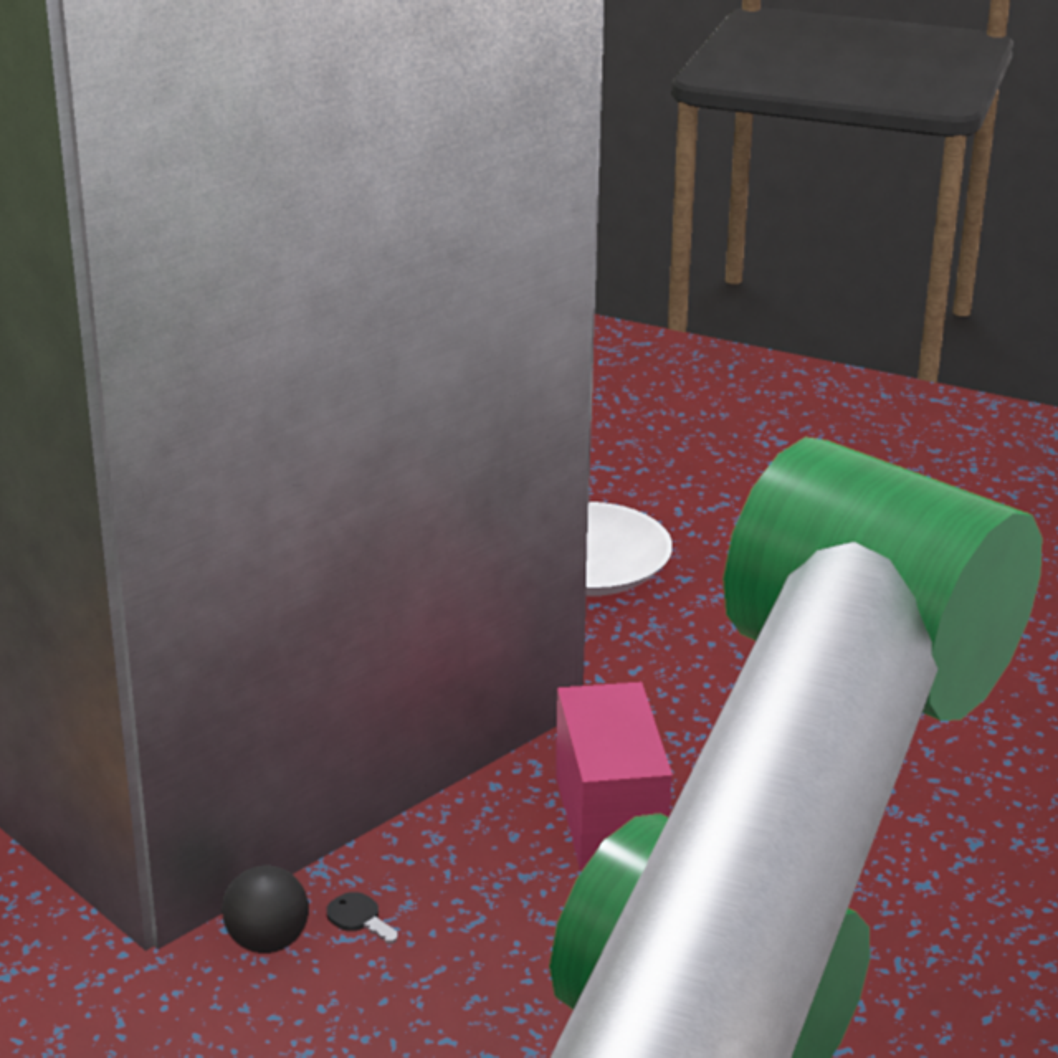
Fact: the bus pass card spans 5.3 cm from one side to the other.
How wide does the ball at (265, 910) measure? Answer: 4.3 cm
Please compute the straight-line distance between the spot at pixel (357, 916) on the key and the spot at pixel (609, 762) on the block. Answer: 15.5 cm
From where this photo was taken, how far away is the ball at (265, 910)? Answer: 106.4 cm
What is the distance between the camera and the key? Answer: 111 cm
